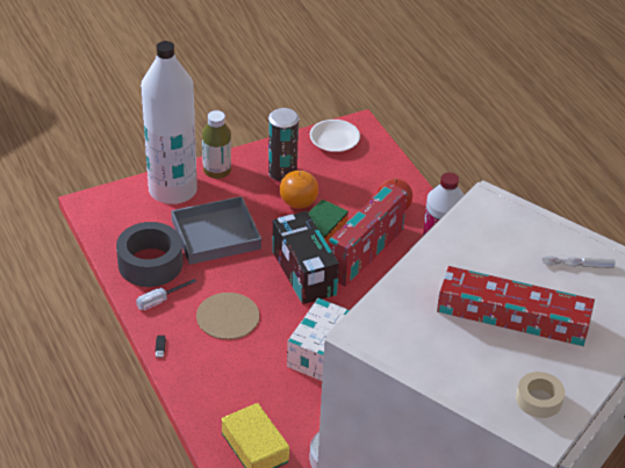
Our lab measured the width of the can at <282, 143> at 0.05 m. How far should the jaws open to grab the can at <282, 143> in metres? You said it's 0.05 m.
